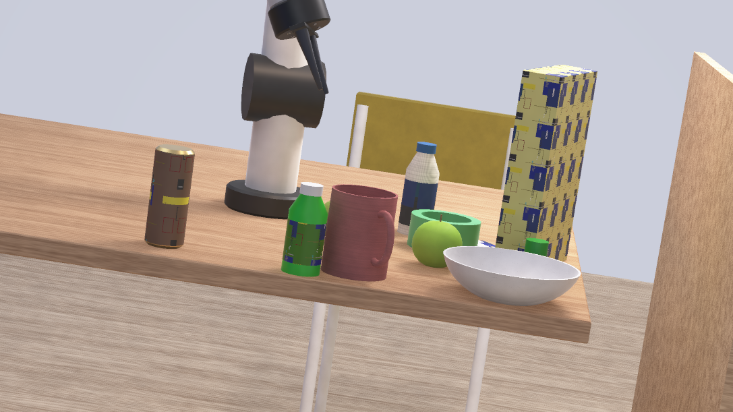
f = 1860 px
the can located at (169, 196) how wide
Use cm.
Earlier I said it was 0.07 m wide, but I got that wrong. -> 5 centimetres
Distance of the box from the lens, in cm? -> 261 centimetres
